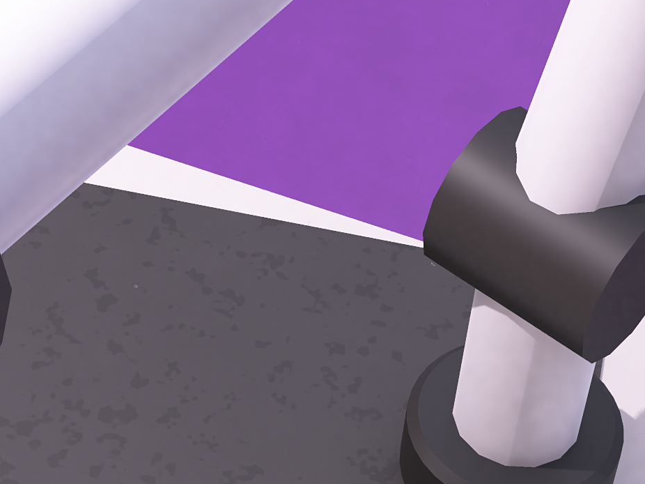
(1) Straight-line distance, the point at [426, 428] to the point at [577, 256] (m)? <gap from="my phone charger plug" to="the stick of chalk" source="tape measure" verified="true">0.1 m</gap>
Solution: 0.133m
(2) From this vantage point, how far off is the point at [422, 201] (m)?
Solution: 2.131m
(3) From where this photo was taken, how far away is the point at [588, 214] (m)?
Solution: 0.821m
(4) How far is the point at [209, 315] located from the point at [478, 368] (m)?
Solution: 0.153m
